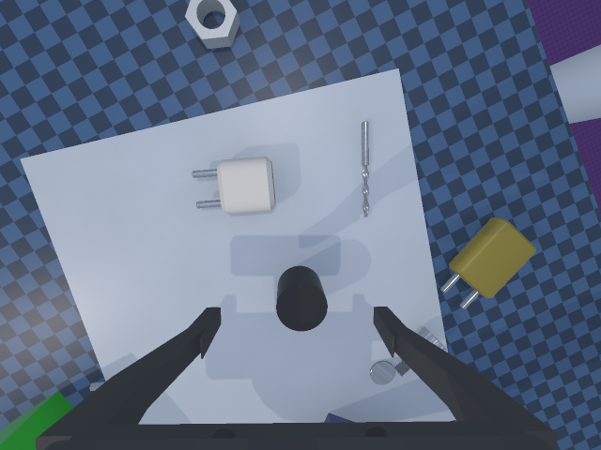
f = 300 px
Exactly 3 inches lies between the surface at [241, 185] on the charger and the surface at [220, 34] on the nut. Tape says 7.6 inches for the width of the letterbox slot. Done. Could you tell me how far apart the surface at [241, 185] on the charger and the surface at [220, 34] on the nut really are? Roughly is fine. 3 inches
